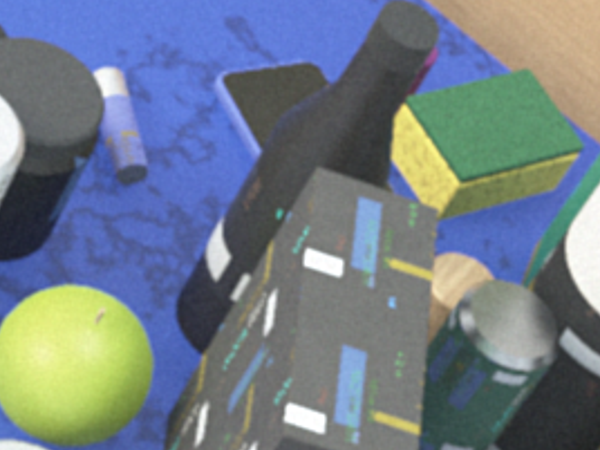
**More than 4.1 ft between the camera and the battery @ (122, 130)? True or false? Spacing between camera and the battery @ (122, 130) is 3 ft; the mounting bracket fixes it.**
false

